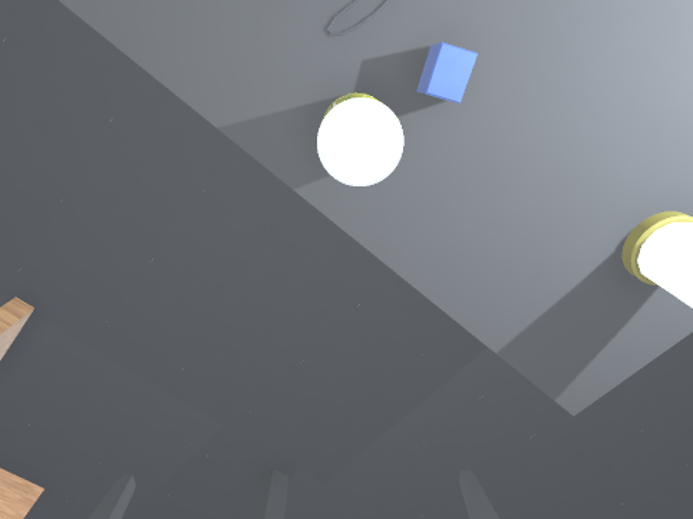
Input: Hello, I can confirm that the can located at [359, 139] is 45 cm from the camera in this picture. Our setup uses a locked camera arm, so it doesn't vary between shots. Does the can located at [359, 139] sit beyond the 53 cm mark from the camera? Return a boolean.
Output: False
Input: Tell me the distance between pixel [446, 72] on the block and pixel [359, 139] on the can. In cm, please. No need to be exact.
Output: 15
